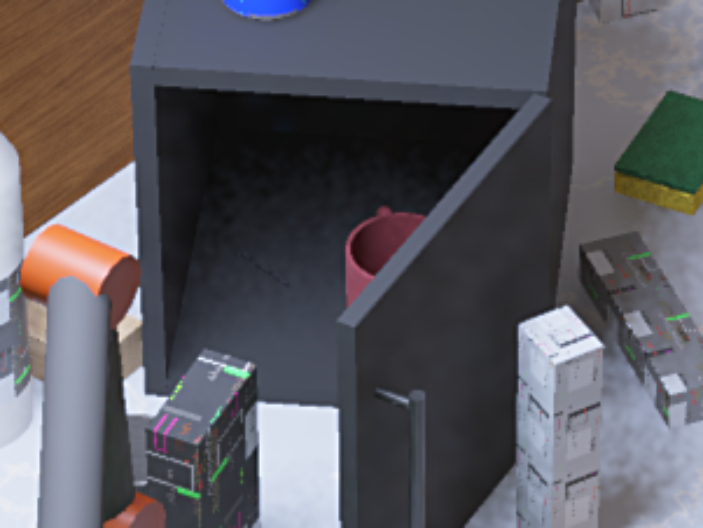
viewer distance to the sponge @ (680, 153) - 4.15 m
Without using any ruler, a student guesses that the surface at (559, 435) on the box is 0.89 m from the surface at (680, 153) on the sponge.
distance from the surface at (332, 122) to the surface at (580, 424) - 0.49 m
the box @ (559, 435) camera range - 3.77 m
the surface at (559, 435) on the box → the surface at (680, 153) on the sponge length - 0.44 m
